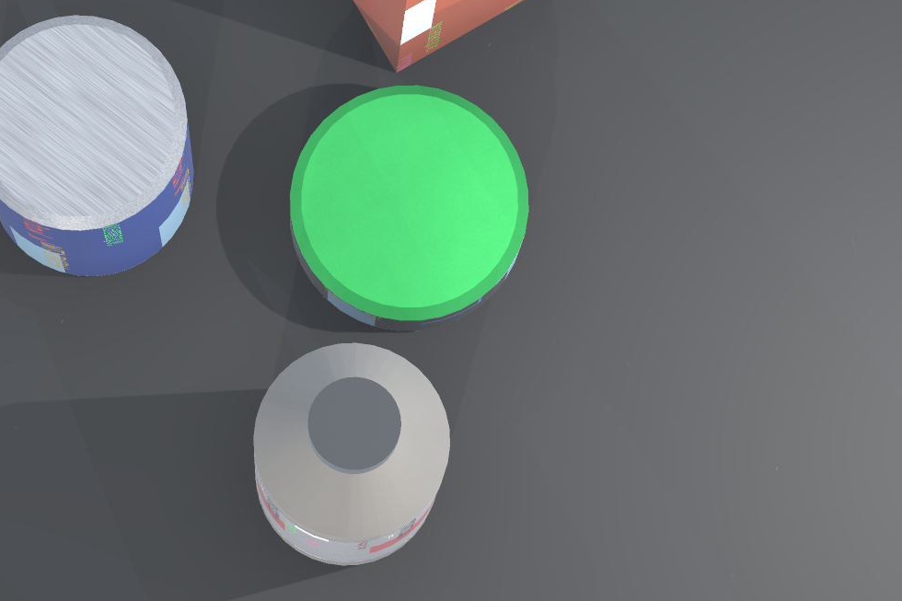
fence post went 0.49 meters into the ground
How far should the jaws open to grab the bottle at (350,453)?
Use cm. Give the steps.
Depth ≈ 133.8 cm
Edges: (254, 454), (448, 454)
Span in the image = 448 − 254 = 194 px
Focal length ≈ 4040 px
True span = depth × span in the image ÷ focal length = 133.8 × 194 ÷ 4040 = 6.4 cm
